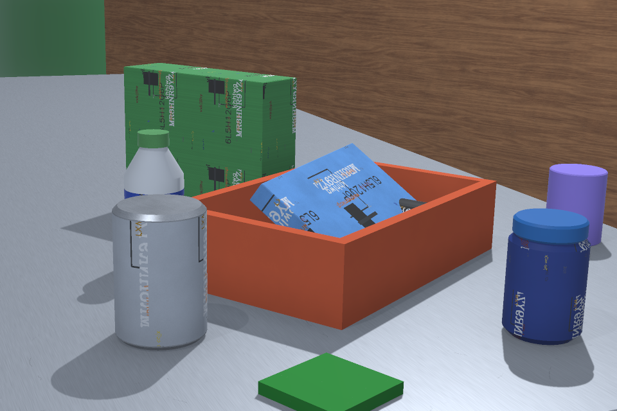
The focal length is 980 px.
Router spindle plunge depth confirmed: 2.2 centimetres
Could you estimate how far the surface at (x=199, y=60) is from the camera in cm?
approx. 573.2 centimetres
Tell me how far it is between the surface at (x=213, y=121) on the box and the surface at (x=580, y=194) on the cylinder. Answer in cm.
approx. 40.7 centimetres
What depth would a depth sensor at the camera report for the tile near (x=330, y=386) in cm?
approx. 68.7 centimetres
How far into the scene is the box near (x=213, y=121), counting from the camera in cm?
approx. 108.4 centimetres
